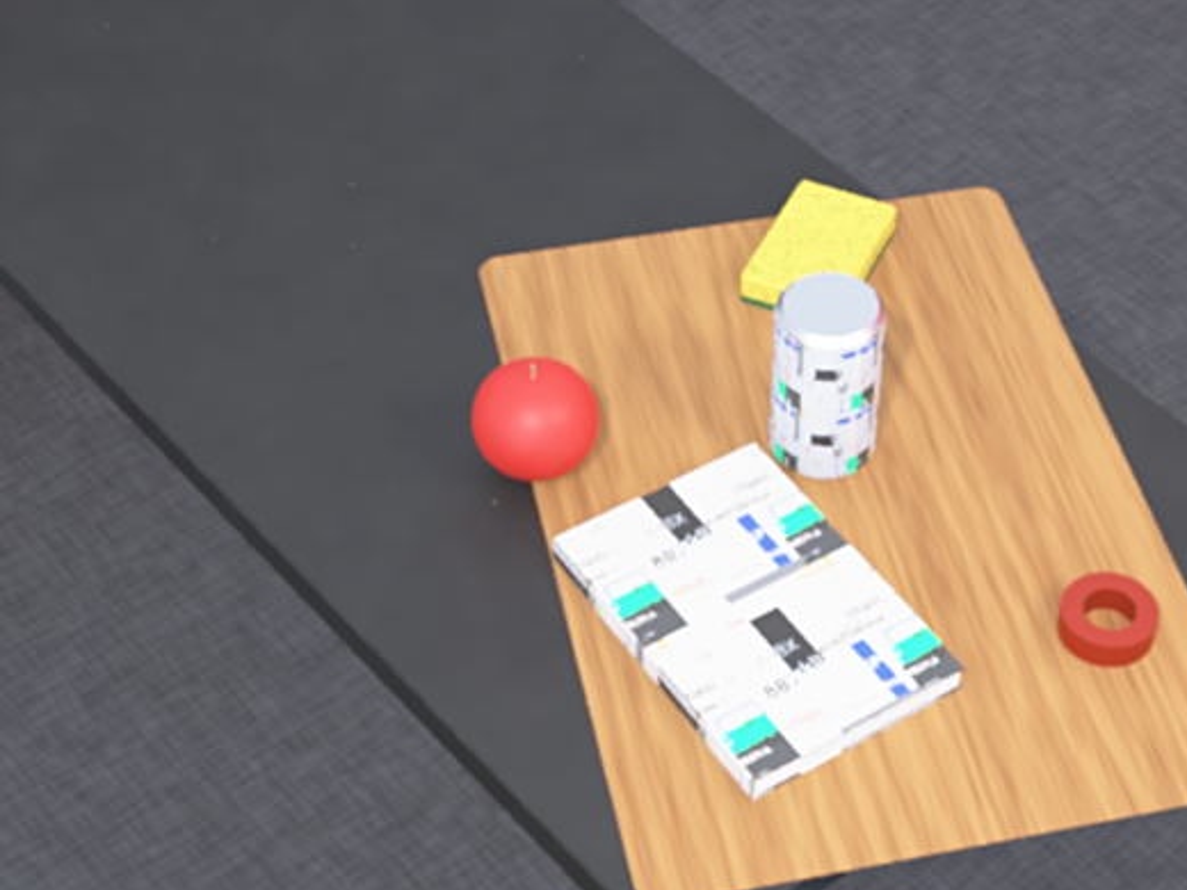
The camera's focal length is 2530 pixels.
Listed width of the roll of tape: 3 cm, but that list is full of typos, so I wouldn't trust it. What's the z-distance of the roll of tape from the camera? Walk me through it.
Actual size ≈ 5.9 cm
Edges: (1058, 620), (1158, 620)
Size in pixels = 1158 - 1058 = 100 px
Depth = focal length × actual size / size in pixels = 2530 × 5.9 / 100 = 149.3 cm
